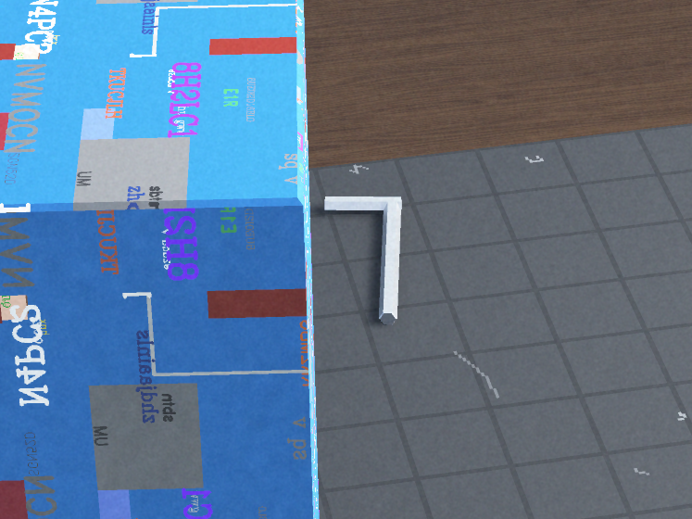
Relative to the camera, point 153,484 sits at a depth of 0.412 metres.
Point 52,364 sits 0.399 metres from the camera.
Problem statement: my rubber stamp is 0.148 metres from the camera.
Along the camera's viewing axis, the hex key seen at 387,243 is 0.695 metres out.
